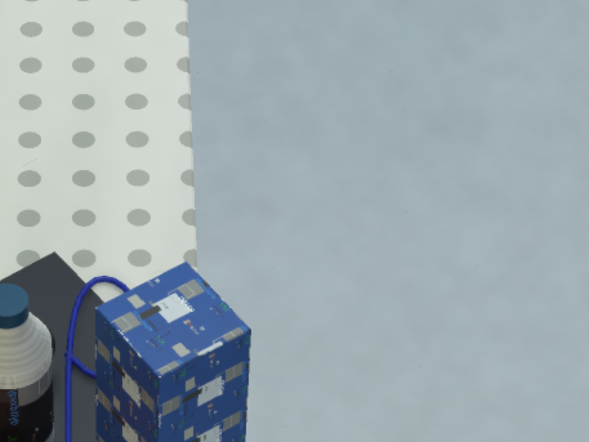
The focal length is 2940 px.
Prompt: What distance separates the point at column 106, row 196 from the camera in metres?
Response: 2.26

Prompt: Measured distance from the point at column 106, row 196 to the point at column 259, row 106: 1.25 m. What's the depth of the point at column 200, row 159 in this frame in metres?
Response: 3.43

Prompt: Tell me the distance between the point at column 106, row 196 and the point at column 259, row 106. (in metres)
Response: 1.25

